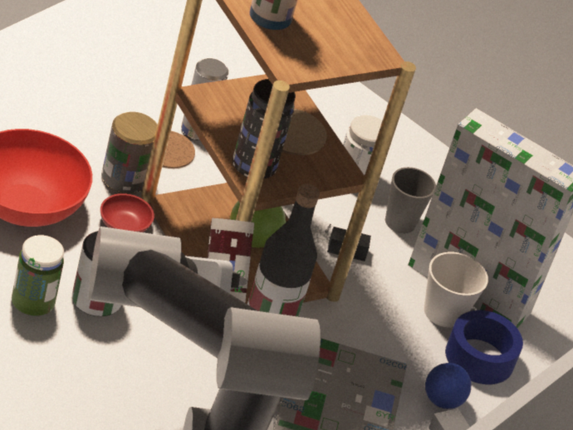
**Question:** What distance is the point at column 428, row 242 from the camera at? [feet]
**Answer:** 10.9 feet.

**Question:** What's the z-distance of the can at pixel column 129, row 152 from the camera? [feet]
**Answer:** 10.8 feet.

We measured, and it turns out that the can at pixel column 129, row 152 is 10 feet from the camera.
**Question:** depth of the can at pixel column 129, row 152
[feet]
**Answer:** 10 feet.

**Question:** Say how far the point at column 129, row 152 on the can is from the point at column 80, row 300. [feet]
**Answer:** 0.8 feet.

